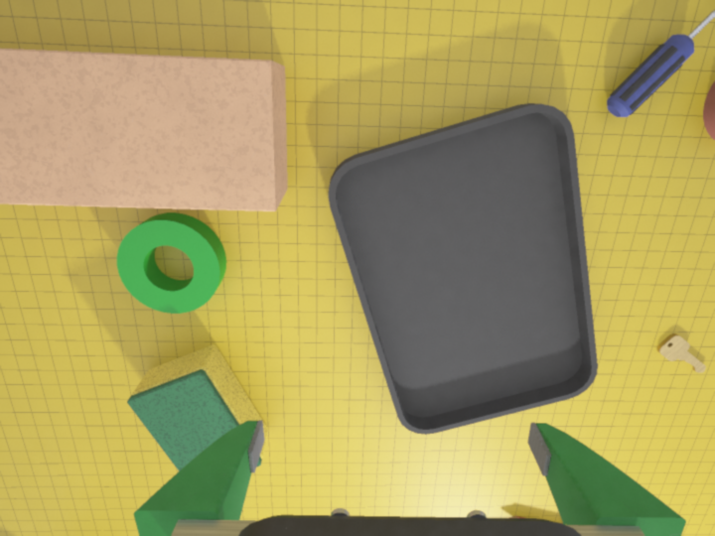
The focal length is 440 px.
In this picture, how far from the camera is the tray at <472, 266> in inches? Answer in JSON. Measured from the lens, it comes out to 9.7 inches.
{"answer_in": 9.7}

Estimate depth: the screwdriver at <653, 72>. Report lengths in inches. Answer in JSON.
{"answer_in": 8}

